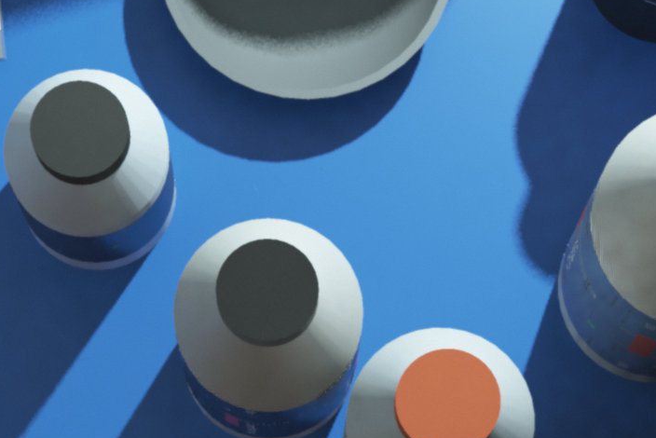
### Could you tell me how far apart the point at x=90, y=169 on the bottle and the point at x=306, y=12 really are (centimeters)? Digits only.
14.2

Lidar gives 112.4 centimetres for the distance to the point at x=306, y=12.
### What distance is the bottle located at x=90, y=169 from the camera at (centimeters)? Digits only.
101

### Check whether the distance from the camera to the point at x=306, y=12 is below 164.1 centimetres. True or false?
True.

